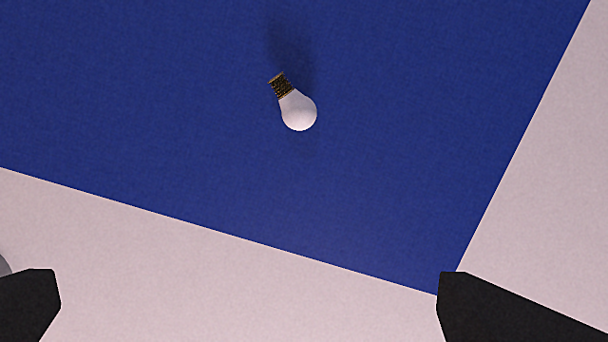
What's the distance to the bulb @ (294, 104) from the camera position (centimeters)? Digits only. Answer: 34.4
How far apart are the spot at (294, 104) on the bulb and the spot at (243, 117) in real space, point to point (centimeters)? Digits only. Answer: 5.3
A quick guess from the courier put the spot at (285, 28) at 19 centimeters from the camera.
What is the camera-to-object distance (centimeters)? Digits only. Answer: 35.2
